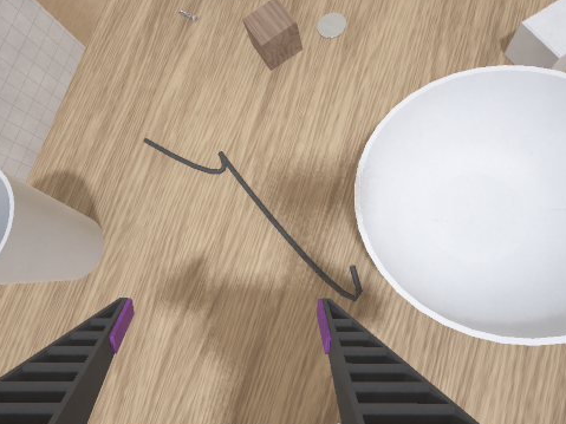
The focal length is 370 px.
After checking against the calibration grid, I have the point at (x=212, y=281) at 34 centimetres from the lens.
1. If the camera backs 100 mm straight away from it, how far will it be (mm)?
440 mm
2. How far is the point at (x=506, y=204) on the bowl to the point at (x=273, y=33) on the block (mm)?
About 246 mm
